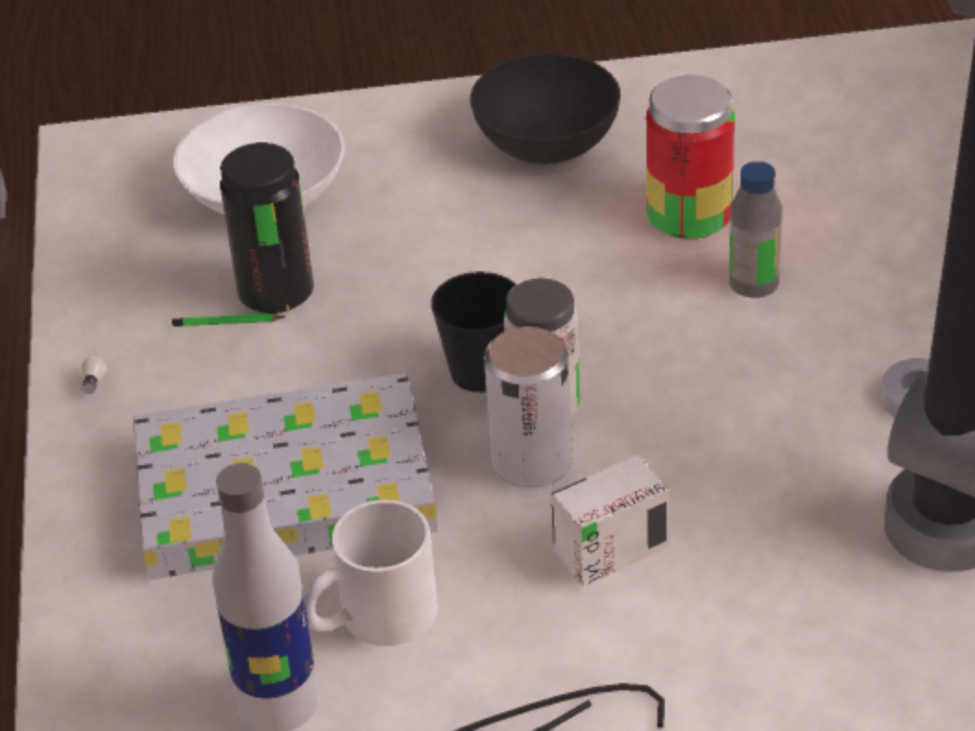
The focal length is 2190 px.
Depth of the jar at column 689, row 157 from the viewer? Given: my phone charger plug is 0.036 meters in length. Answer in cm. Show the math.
Real span ≈ 14.9 cm
Opposite edges: (690, 76), (690, 239)
Span in the image = 239 - 76 = 163 px
Distance = focal length * real span / span in the image = 2190 * 14.9 / 163 = 200.2 cm
